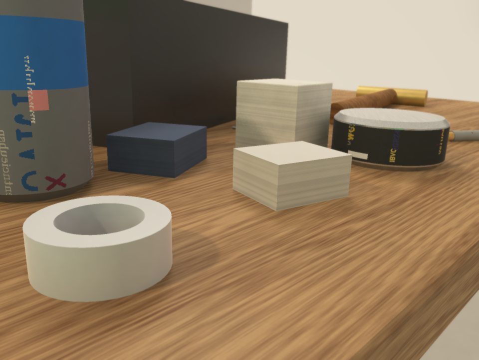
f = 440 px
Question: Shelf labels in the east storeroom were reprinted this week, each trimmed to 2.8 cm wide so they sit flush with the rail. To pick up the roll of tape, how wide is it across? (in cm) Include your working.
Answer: Depth ≈ 15.4 cm
Edge pixels: (26, 254), (172, 242)
Size in pixels = √((172 - 26)² + (254 - 242)²) = 146 px
Physical size = depth · size in pixels / focal length = 15.4 · 146 / 440 = 5.1 cm
